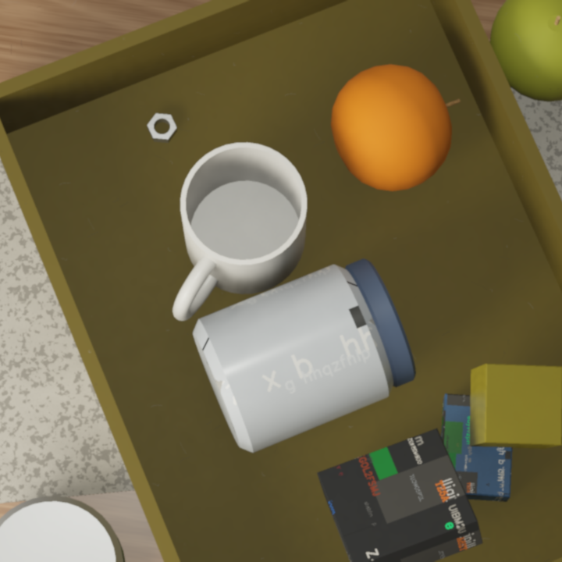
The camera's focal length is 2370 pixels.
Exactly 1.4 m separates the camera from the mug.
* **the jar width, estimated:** 0.1 m.
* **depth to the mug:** 1.4 m.
